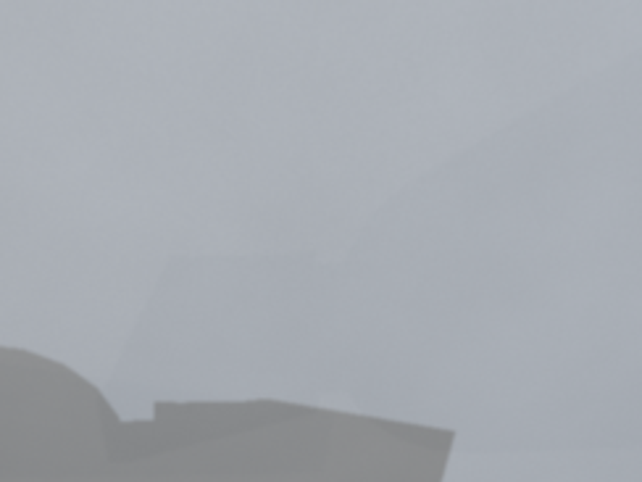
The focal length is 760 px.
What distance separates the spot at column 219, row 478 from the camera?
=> Roughly 153 millimeters.
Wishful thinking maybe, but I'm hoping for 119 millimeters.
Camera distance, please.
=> Roughly 153 millimeters.
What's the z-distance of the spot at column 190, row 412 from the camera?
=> Roughly 143 millimeters.
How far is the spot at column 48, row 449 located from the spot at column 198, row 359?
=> Roughly 38 millimeters.
